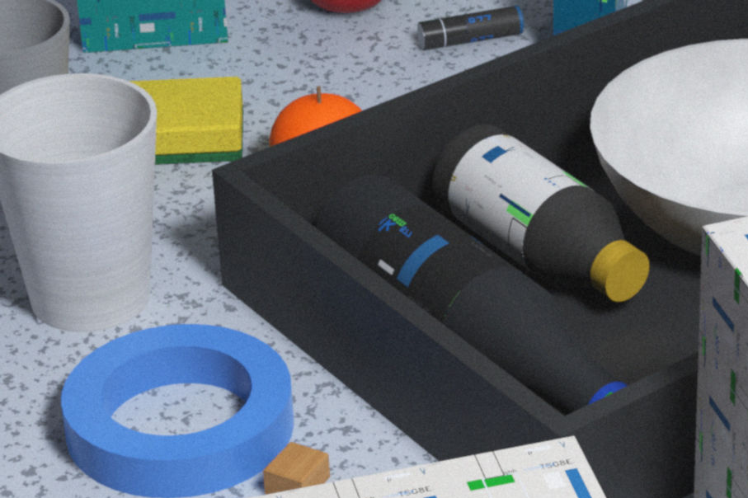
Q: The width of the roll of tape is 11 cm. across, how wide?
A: 11 cm
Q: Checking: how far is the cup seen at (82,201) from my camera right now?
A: About 138 cm
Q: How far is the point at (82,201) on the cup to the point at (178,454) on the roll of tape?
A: About 15 cm
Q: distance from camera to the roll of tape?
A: About 132 cm
